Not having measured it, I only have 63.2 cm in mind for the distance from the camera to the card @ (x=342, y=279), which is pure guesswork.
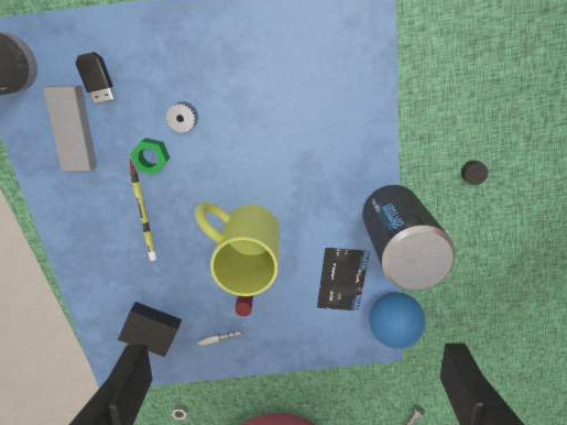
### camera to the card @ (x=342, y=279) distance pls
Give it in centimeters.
51.4 cm

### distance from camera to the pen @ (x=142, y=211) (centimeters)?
47.9 cm

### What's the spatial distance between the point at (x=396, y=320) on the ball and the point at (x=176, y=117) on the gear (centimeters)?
32.1 cm

